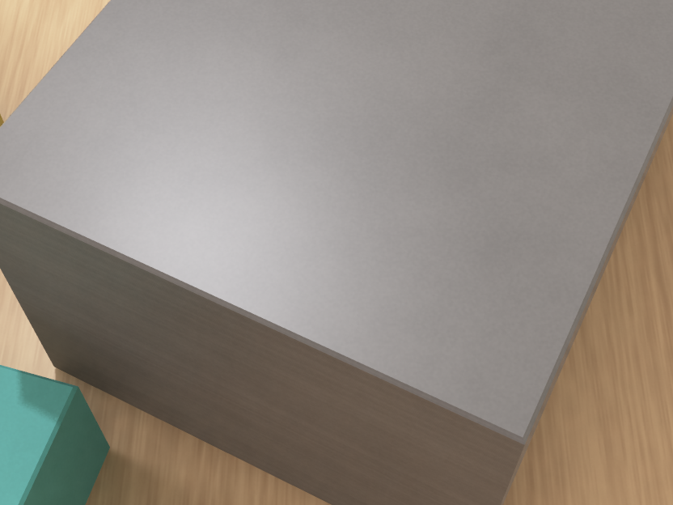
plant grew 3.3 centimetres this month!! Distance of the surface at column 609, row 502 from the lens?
Approx. 26.5 centimetres.
